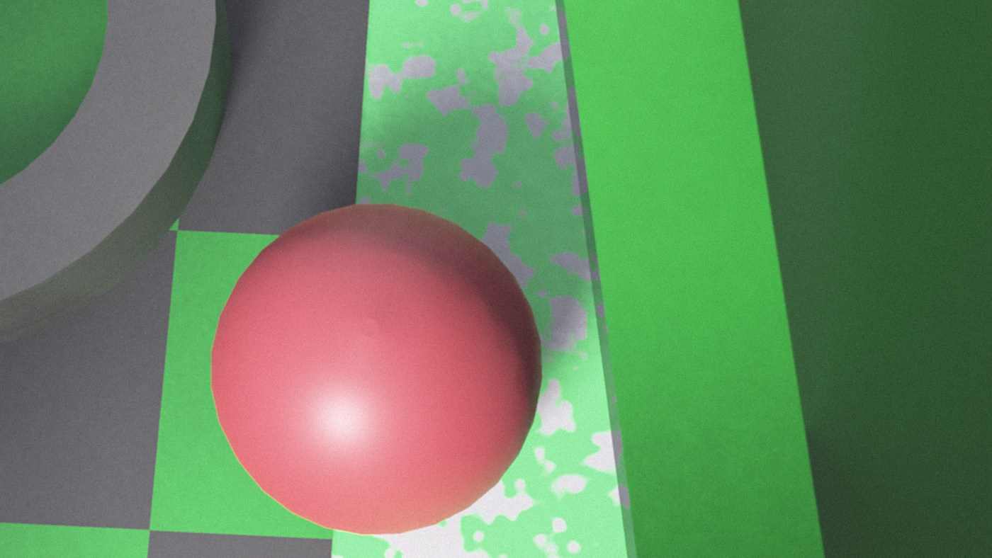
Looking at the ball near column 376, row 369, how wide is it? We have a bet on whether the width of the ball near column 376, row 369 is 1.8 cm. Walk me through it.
Distance ≈ 34.4 cm
Edges: (244, 270), (508, 468)
Apparent size = √((508 − 244)² + (468 − 270)²) = 330 px
Focal length ≈ 2060 px
Physical size = distance × apparent size / focal length = 34.4 × 330 / 2060 = 5.5 cm
